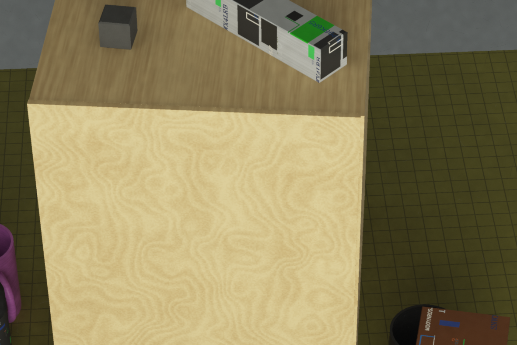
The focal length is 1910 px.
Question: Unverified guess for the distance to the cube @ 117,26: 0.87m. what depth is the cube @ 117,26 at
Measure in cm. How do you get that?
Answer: True size ≈ 3.9 cm
Edge pixels: (98, 25), (137, 28)
Apparent size = √((137 − 98)² + (28 − 25)²) = 39 px
Depth = focal length × true size / apparent size = 1910 × 3.9 / 39 = 191.0 cm
